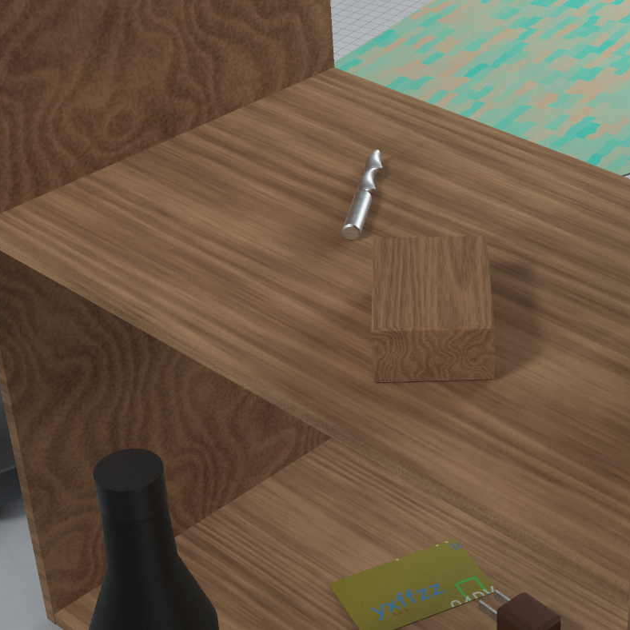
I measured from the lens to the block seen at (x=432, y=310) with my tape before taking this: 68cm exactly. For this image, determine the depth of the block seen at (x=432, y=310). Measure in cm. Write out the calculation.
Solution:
Distance from the camera ~ 68.0 cm (as stated)
Answer: 68.0 cm
